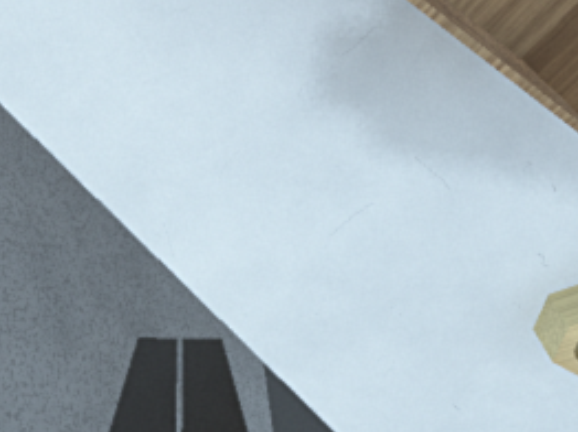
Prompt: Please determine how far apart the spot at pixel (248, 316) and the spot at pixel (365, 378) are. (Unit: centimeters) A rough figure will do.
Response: 6

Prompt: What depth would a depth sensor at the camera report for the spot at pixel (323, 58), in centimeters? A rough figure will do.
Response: 21

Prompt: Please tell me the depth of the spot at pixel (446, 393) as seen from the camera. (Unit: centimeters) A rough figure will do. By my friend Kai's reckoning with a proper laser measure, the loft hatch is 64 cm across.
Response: 31

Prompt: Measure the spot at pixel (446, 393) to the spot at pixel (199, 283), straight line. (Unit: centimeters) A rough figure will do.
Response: 12

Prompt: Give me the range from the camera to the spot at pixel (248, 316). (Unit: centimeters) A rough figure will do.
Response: 27

